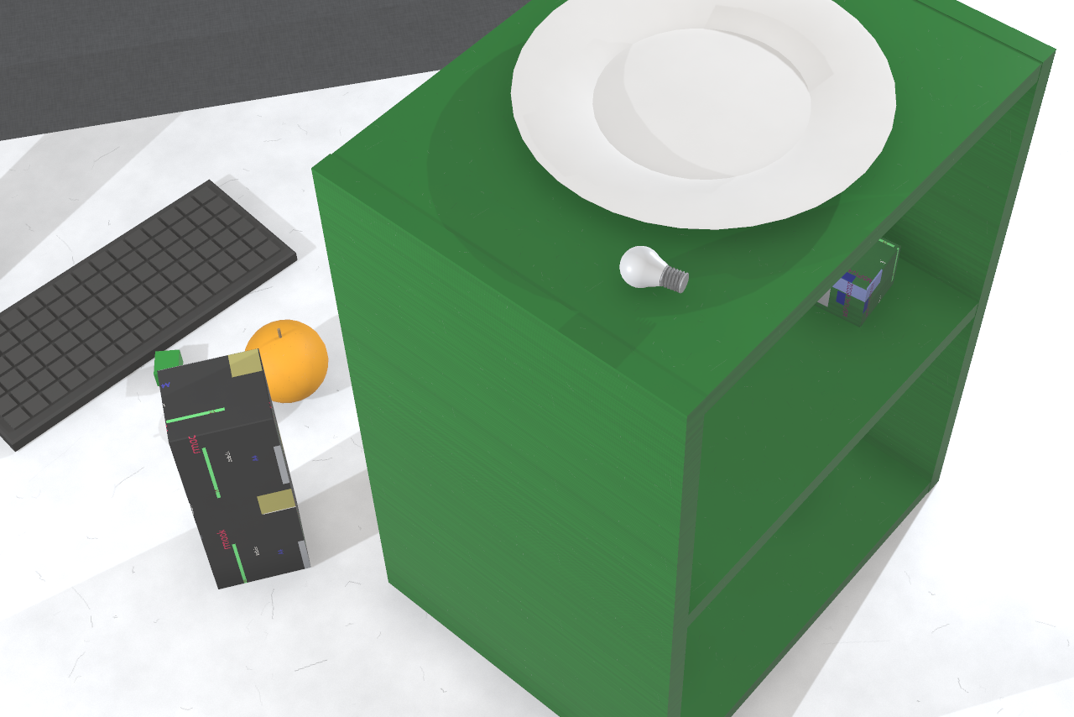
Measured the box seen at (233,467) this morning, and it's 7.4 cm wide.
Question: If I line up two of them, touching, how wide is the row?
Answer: 14.8 cm

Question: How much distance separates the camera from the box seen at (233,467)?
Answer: 123.4 cm

